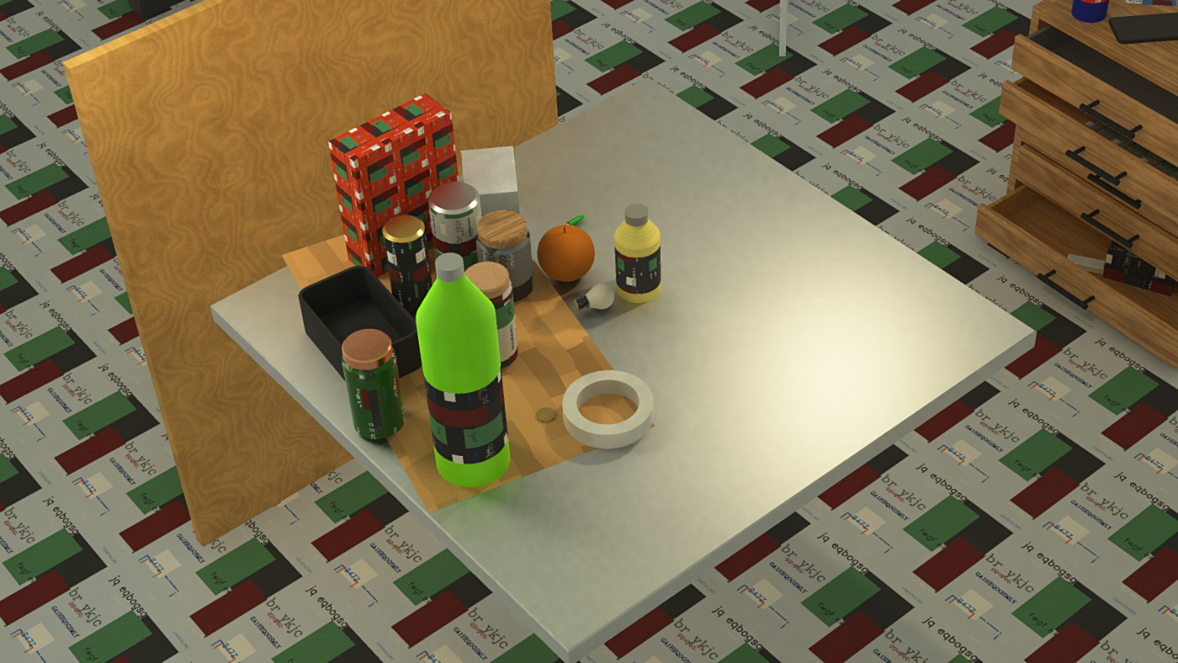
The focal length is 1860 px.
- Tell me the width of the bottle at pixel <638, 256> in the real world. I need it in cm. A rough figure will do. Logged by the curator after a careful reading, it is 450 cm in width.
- About 6 cm, going by the photo. Is 450 cm a typo?
